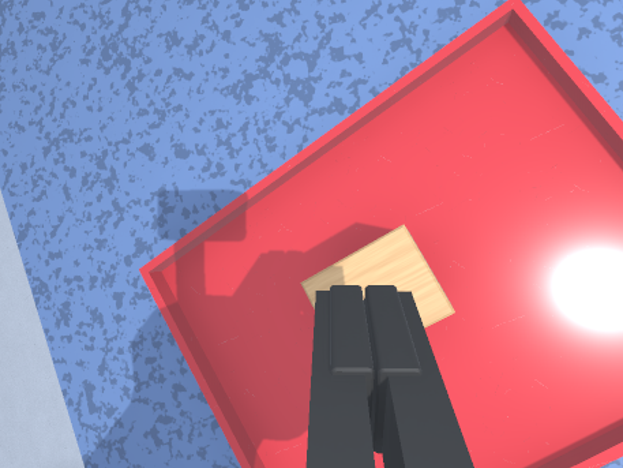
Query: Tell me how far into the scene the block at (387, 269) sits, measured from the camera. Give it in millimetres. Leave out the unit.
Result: 172
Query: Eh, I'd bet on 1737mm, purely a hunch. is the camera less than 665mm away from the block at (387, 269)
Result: yes
